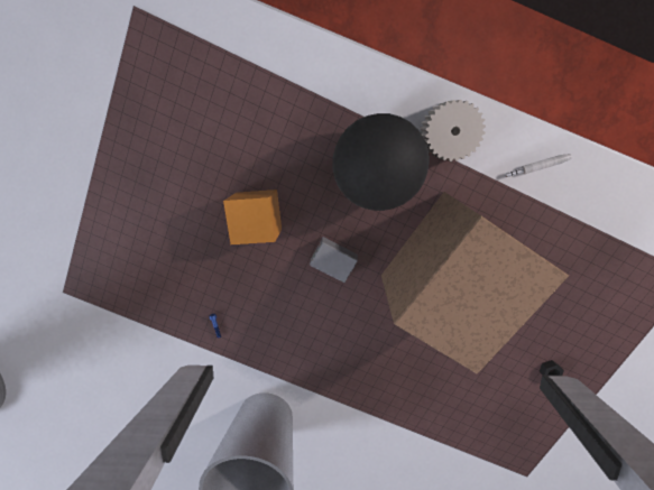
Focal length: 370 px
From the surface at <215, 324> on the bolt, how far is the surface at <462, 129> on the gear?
262 mm
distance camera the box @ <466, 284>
230 mm
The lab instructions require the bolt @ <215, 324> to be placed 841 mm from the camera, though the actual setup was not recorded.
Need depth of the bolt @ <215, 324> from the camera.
336 mm
